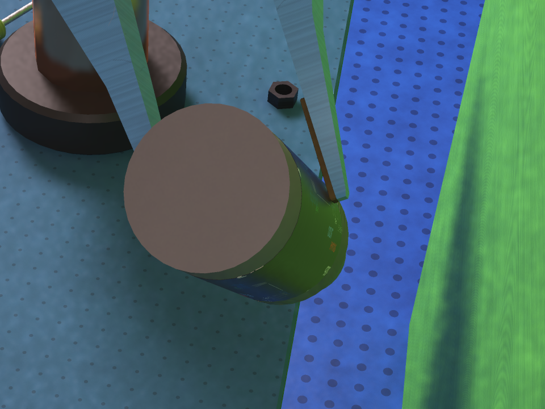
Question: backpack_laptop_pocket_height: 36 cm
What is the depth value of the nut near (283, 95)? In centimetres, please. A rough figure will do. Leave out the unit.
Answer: 89

